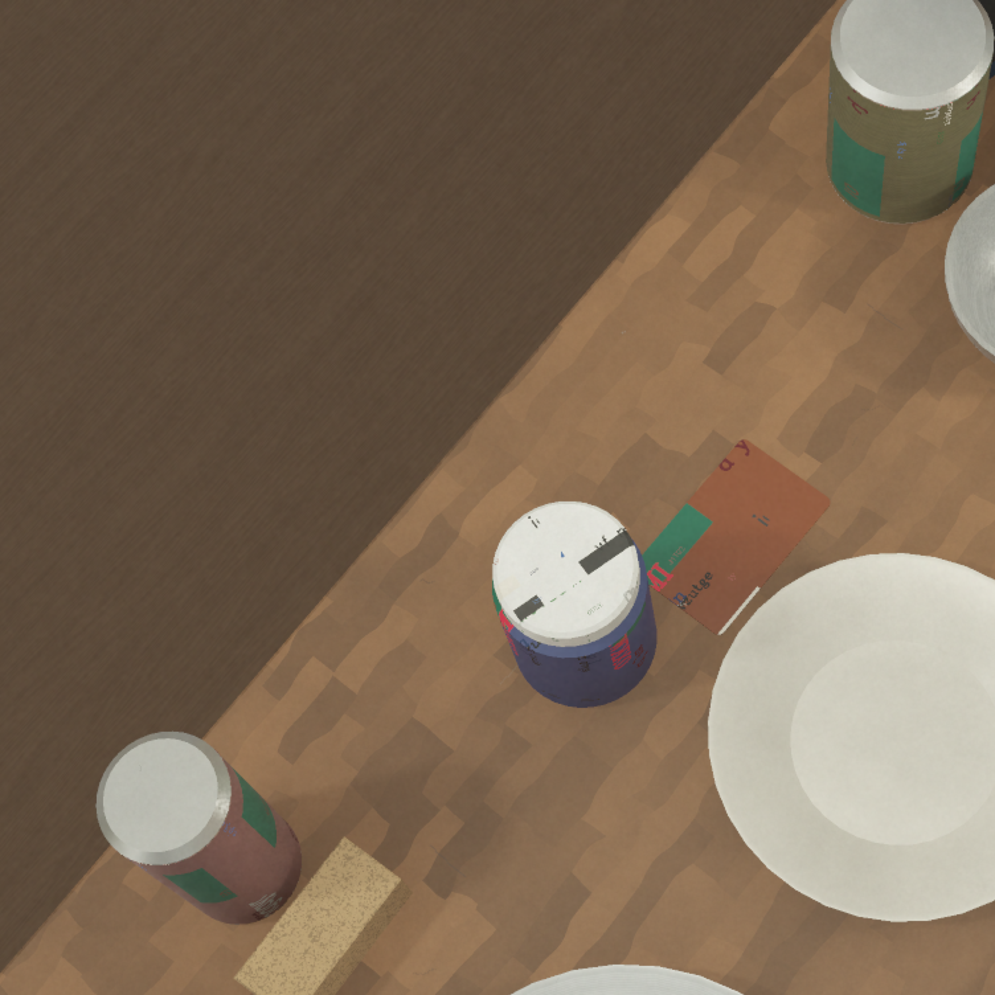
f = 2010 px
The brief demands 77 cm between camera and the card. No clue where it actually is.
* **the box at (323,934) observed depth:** 85.9 cm.
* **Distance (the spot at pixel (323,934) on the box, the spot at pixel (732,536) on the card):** 26.1 cm.
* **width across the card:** 5.3 cm.
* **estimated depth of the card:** 94.7 cm.
